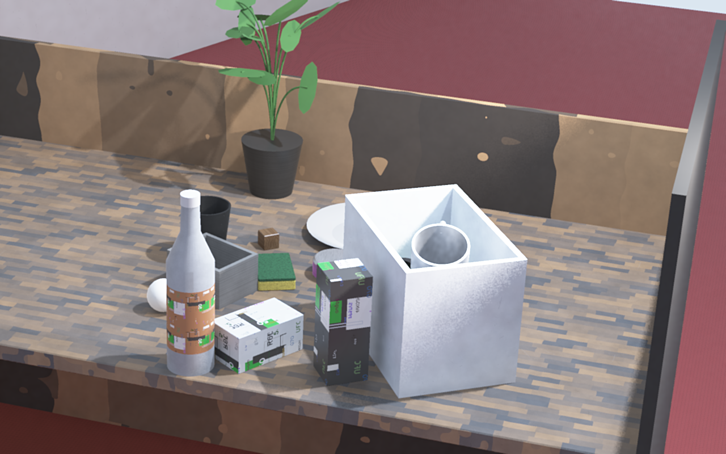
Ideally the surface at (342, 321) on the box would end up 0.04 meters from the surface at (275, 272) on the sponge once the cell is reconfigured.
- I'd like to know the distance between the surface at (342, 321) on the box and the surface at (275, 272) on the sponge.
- ~0.37 meters
